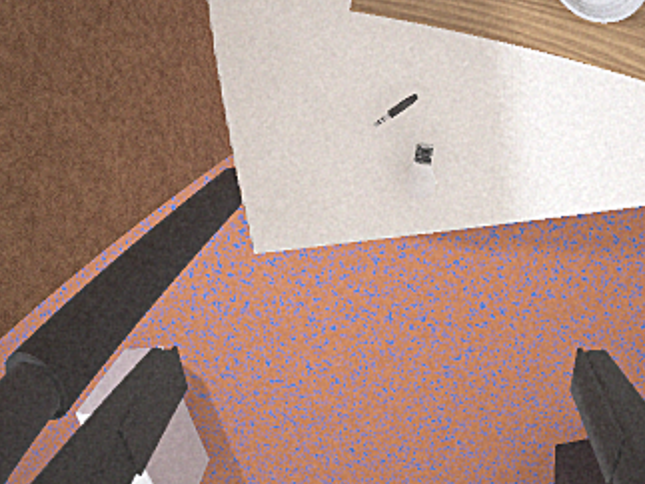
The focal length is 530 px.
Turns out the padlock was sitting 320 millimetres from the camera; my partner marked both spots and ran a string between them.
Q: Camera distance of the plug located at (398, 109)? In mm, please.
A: around 385 millimetres
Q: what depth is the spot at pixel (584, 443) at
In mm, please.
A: around 1411 millimetres
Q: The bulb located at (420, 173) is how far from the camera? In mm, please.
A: around 384 millimetres
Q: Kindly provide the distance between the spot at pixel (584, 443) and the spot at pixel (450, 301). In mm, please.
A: around 668 millimetres
